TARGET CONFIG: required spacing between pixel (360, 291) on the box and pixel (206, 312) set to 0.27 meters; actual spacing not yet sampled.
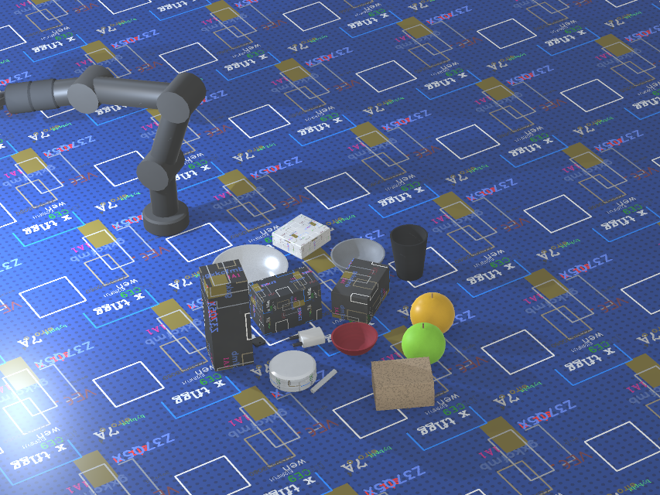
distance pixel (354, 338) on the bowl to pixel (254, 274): 0.28 meters
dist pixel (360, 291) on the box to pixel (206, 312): 0.31 meters
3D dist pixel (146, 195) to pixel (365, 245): 0.5 meters
